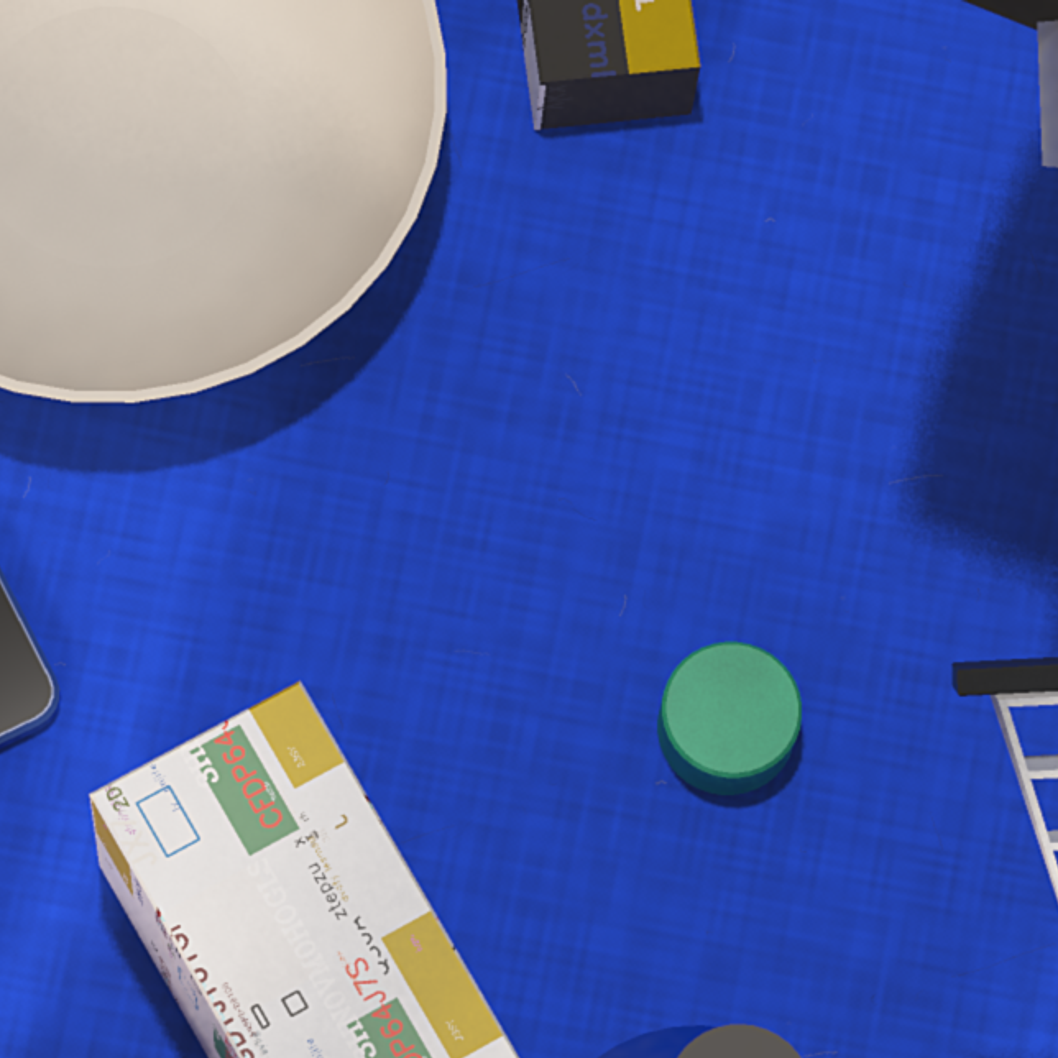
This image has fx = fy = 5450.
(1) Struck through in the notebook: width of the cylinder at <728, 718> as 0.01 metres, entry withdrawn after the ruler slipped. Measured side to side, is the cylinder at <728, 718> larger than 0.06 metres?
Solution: nope
